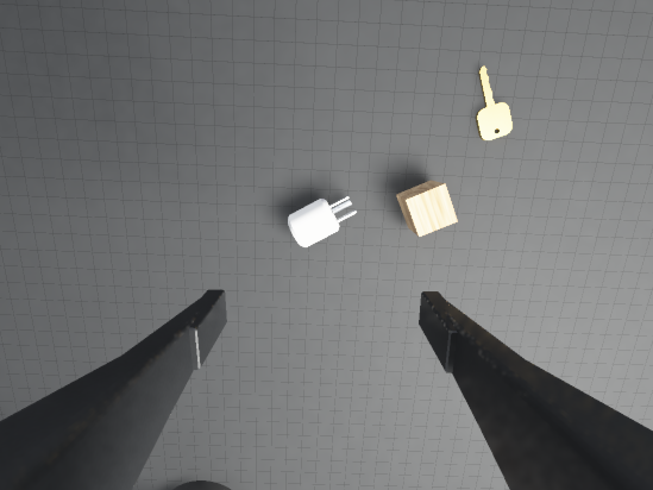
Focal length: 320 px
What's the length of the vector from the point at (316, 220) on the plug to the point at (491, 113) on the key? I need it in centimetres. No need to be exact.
approximately 16 cm

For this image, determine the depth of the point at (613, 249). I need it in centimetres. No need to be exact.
approximately 29 cm

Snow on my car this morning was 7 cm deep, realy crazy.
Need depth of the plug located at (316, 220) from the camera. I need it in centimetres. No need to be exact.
approximately 24 cm

